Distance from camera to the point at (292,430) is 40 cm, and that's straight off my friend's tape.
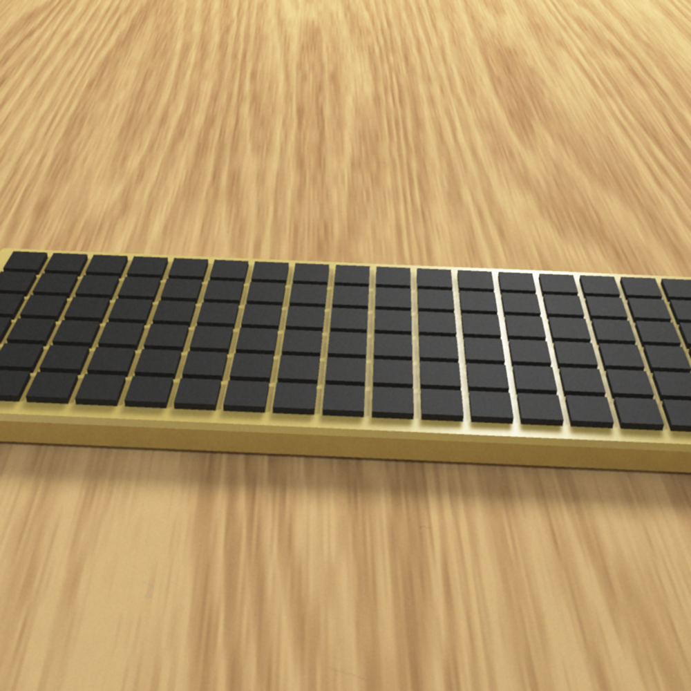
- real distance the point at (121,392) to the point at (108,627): 10.6 cm
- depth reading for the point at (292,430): 40 cm
